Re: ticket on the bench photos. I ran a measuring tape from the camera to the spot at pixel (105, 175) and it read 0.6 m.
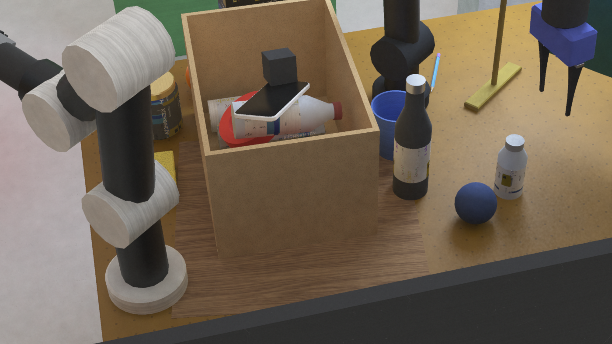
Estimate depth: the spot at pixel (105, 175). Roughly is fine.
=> The camera is 0.6 m from the spot at pixel (105, 175).
